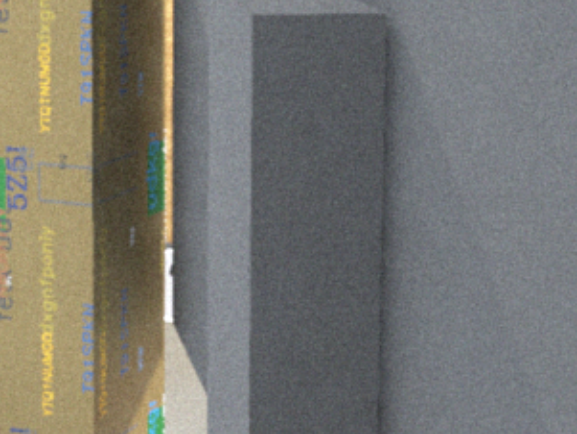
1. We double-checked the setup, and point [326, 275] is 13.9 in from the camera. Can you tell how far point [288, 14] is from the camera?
13.4 in
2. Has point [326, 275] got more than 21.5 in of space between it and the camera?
no
